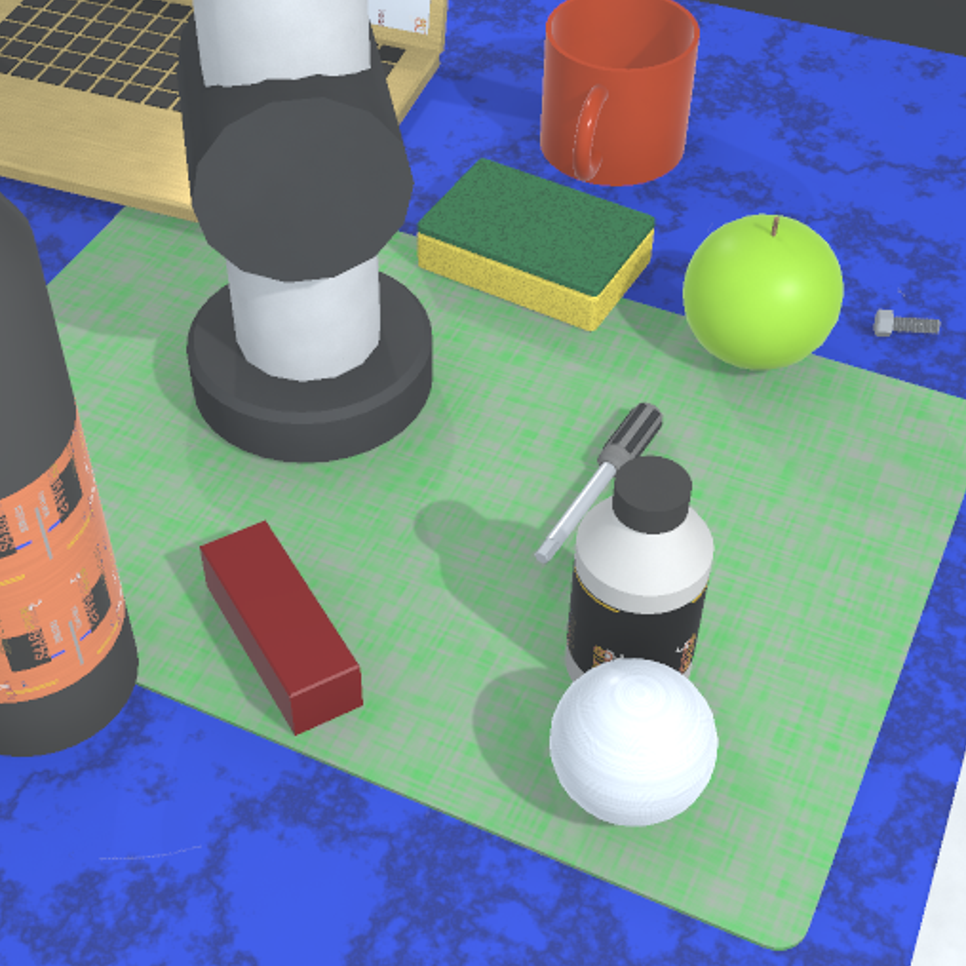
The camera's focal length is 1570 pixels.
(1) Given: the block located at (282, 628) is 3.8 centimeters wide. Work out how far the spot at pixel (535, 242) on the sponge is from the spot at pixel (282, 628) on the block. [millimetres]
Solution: Approx. 287 millimetres.
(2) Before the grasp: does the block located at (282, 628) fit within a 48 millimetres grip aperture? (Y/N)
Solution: Y.
